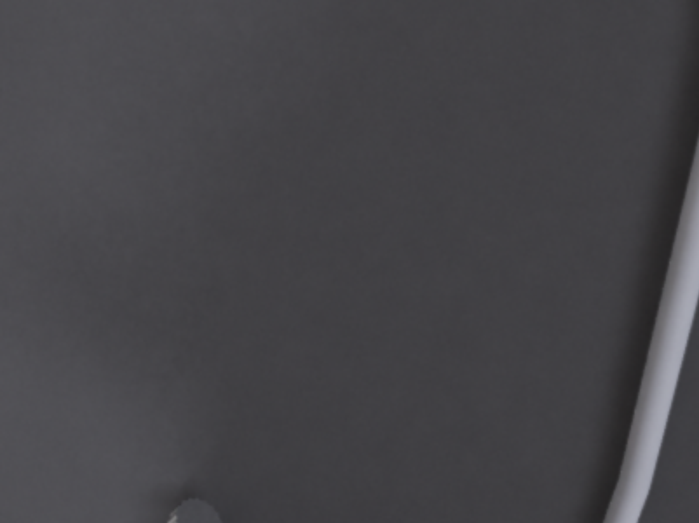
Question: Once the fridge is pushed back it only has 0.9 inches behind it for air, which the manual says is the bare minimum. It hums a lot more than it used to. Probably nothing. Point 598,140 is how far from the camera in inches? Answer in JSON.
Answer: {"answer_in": 3.4}

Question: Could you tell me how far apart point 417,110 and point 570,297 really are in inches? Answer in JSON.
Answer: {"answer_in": 1}

